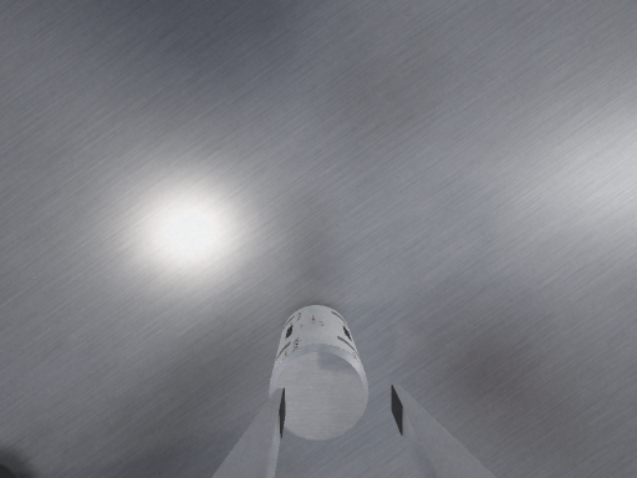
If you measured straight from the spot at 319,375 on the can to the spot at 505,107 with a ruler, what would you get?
About 12.8 in.
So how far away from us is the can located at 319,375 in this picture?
About 8.6 in.
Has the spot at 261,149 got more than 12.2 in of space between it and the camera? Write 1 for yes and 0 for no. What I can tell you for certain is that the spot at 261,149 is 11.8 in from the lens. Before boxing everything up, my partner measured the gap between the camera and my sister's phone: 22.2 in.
0.
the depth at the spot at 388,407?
About 12.6 in.
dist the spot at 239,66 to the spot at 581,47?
About 13.5 in.
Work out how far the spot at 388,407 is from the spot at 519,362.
About 5.8 in.
